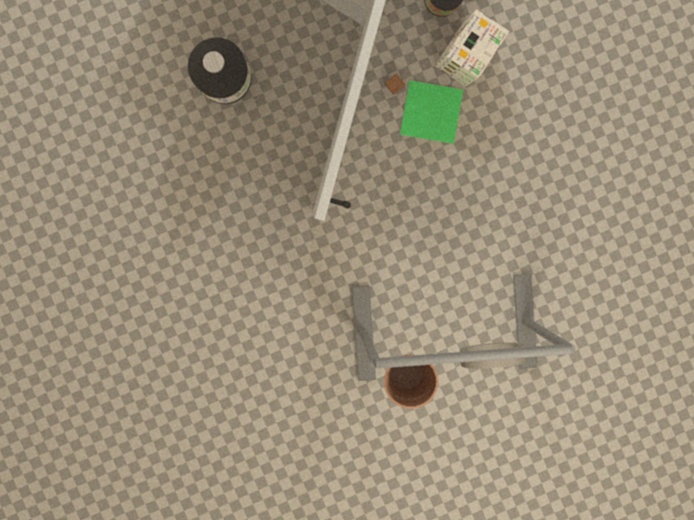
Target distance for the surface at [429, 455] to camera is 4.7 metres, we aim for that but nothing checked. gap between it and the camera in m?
About 2.4 metres.
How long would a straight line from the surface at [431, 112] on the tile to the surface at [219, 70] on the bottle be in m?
About 0.5 metres.
